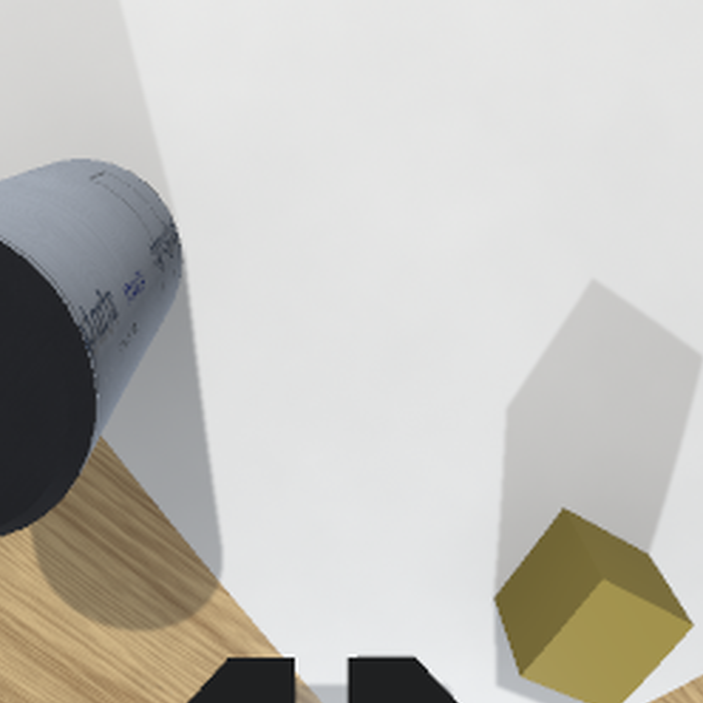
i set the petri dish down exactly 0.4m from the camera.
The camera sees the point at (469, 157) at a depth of 0.24m.
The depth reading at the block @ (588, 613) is 0.25m.
